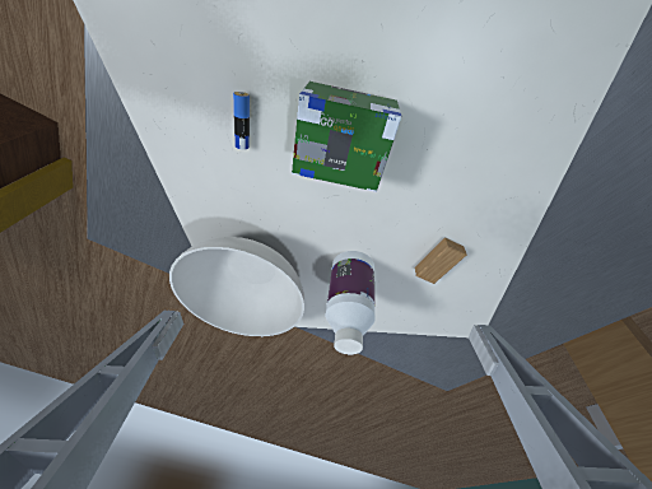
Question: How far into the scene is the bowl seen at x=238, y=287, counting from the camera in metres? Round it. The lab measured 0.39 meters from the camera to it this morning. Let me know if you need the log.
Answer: 0.39 meters

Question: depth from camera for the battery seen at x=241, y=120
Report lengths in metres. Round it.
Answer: 0.24 meters

